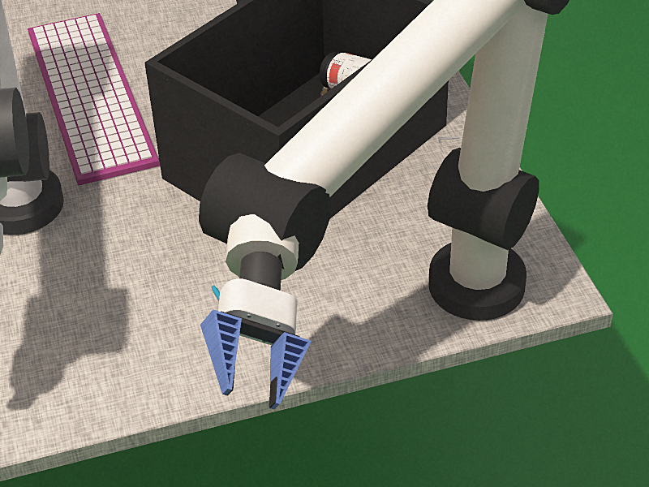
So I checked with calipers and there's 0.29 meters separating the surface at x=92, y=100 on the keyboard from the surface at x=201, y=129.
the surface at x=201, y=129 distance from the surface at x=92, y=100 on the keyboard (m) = 0.29
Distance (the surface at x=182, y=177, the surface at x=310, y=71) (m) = 0.28
